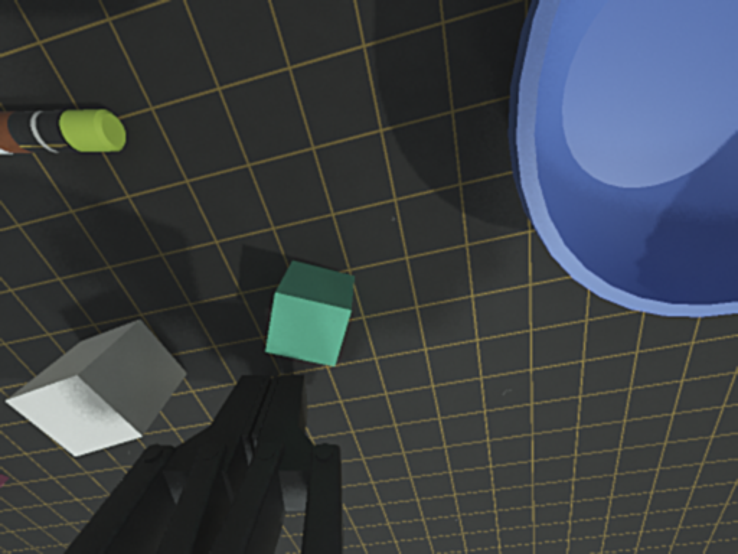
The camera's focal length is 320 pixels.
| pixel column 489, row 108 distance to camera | 0.08 m |
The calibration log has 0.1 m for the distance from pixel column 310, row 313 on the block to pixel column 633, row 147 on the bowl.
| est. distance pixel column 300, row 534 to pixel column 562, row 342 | 0.18 m |
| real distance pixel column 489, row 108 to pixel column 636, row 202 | 0.05 m |
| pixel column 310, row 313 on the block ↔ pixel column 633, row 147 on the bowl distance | 0.1 m |
